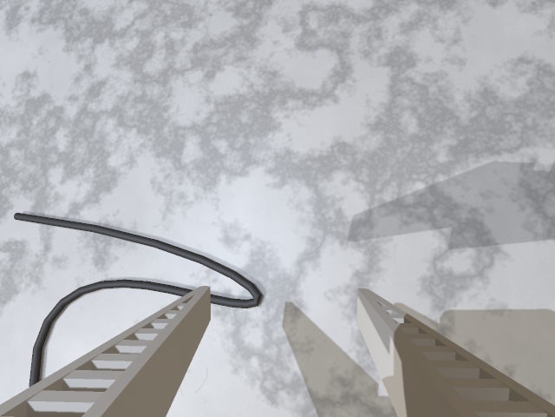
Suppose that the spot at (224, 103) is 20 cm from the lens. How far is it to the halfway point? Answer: It works out to 10 cm.
